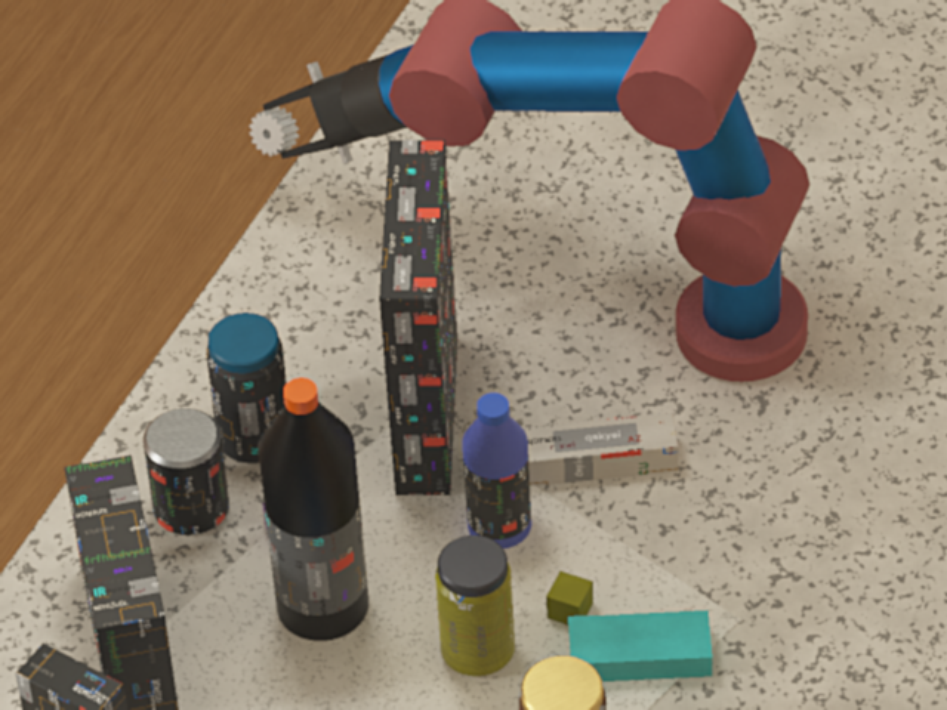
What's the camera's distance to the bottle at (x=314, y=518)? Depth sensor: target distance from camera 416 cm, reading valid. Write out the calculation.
Depth ≈ 416.0 cm (your figure)
No estimate is needed, so the answer is 416.0 cm.
